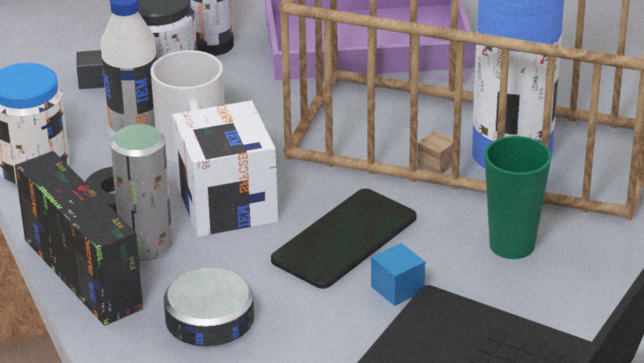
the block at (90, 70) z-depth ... 6.8 ft
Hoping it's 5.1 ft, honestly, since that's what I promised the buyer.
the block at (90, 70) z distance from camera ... 6.8 ft
